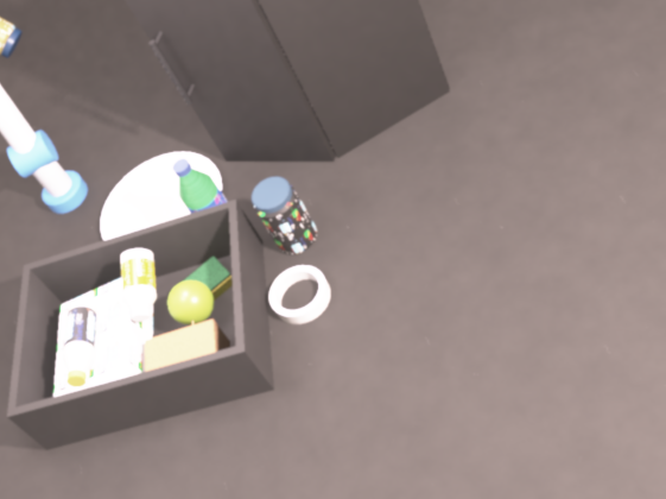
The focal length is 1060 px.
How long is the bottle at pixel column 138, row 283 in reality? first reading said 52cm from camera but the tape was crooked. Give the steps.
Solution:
Distance from the camera ≈ 172.3 cm
Edge pixels: (136, 249), (140, 320)
Size in pixels = √((140 − 136)² + (320 − 249)²) = 71 px
True size = distance from the camera × size in pixels ÷ focal length = 172.3 × 71 ÷ 1060 = 11.5 cm
